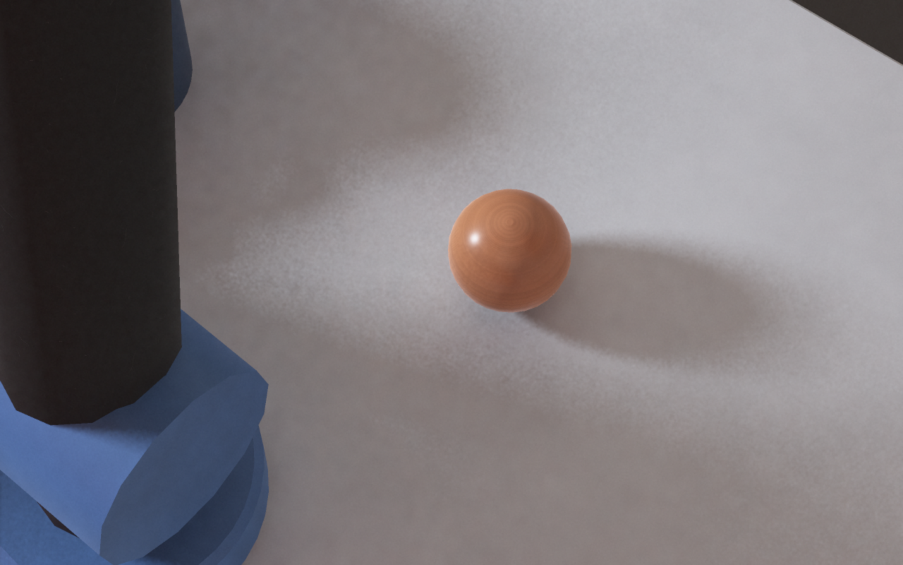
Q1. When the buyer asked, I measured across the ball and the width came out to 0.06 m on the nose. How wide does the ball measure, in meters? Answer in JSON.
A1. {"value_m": 0.06}

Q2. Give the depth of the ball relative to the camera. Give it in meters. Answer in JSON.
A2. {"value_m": 1.34}

